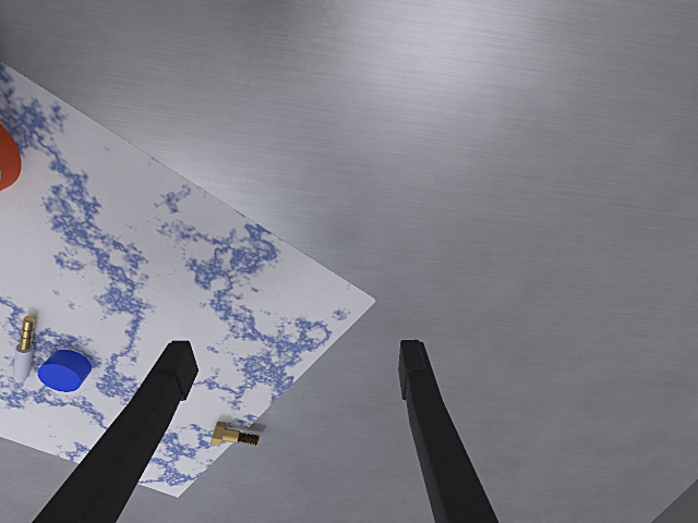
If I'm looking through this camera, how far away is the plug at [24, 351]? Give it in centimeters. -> 26.9 cm
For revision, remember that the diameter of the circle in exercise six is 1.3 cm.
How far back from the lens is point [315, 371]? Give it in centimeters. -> 29.4 cm
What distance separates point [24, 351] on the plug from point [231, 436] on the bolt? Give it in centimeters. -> 16.1 cm
